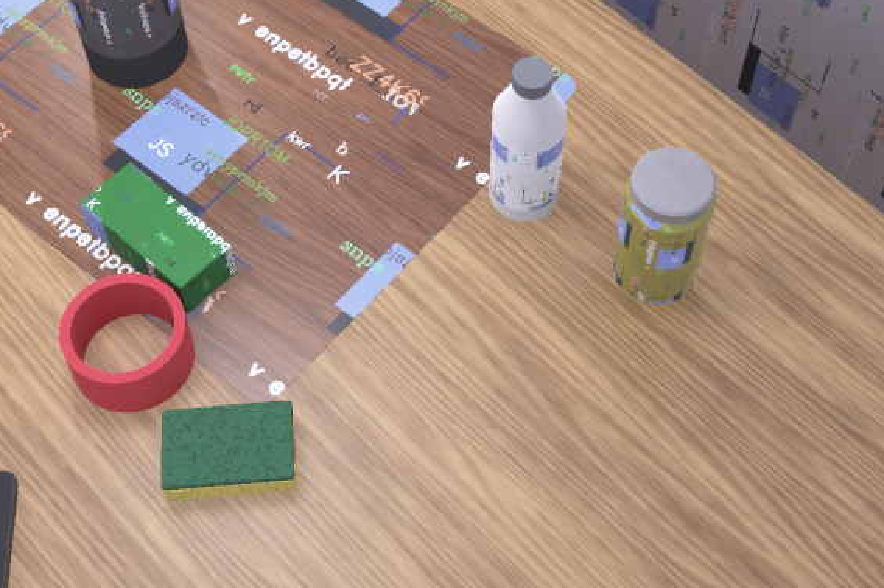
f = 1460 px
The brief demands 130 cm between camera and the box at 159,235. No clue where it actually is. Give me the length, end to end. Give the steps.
Depth ≈ 114.5 cm
Edge pixels: (101, 187), (218, 287)
Span in the image = √((218 - 101)² + (287 - 187)²) = 154 px
True span = depth · span in the image / focal length = 114.5 · 154 / 1460 = 12.1 cm
